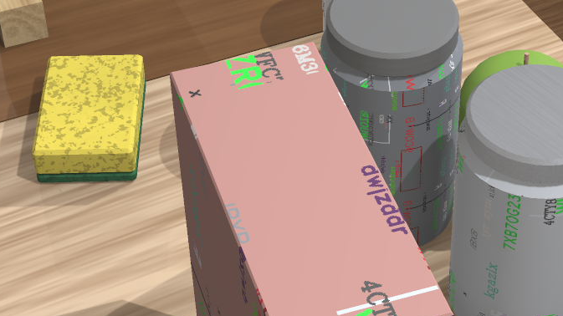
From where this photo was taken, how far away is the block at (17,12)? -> 92.6 centimeters
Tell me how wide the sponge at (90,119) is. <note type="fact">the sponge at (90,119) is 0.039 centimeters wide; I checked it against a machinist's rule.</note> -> It looks closer to 5.8 centimeters, so I'd double-check that 0.039 centimeters.
